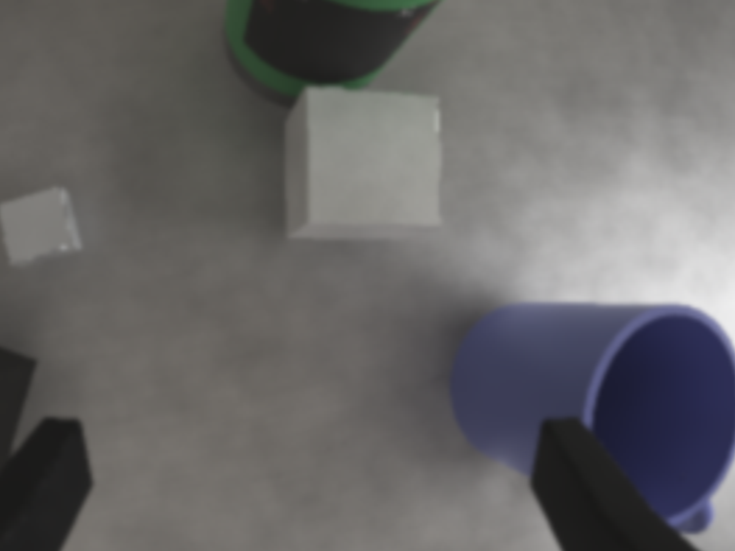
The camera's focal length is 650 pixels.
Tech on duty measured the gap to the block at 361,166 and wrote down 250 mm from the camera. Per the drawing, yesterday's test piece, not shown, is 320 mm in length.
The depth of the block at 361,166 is 250 mm.
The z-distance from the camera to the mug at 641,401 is 285 mm.
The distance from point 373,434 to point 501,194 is 136 mm.
